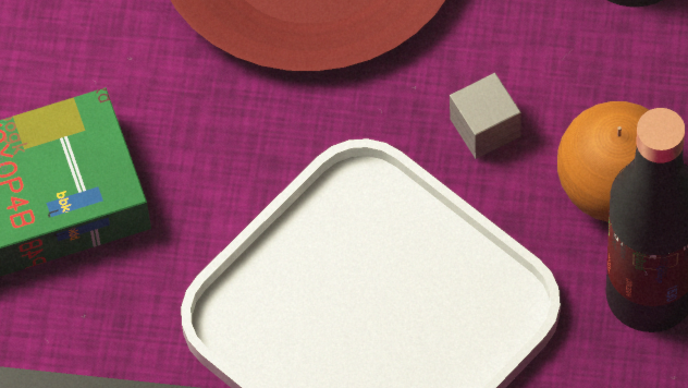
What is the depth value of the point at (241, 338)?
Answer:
2.9 m.
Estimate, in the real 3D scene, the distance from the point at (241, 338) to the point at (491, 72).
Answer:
0.3 m.
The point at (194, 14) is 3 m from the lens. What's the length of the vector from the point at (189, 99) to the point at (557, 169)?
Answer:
0.3 m.
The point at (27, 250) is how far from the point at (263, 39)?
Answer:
0.2 m.
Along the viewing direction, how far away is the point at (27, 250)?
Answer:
2.9 m.
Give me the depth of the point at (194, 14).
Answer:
3 m.
